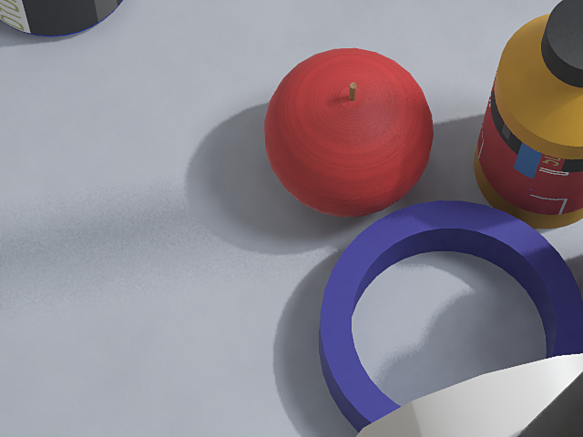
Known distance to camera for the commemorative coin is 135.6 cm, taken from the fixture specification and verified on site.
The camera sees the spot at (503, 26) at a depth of 70.9 cm.
